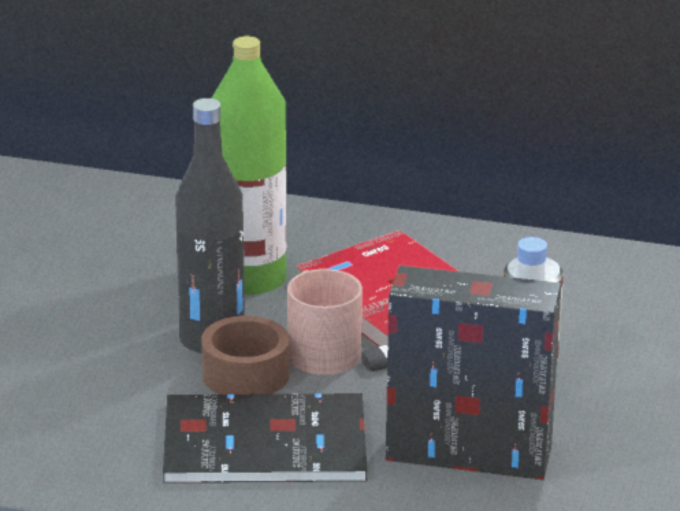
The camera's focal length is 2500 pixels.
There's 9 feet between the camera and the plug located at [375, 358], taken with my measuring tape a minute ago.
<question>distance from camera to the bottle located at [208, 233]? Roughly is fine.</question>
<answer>Roughly 9 feet</answer>
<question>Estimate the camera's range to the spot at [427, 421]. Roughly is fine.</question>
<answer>Roughly 8 feet</answer>
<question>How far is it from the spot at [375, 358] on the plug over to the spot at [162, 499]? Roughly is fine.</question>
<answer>Roughly 1 foot</answer>
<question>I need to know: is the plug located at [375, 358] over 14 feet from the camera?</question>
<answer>No</answer>
